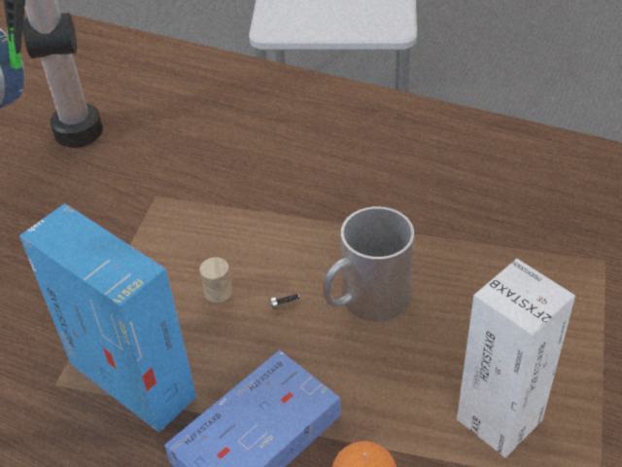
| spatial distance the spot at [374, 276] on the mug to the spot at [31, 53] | 57.8 centimetres |
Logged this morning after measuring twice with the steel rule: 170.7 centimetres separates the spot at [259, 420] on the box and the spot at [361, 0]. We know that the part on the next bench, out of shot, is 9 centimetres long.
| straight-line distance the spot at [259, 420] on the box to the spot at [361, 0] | 170.7 centimetres |
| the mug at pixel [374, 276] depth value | 100.9 centimetres |
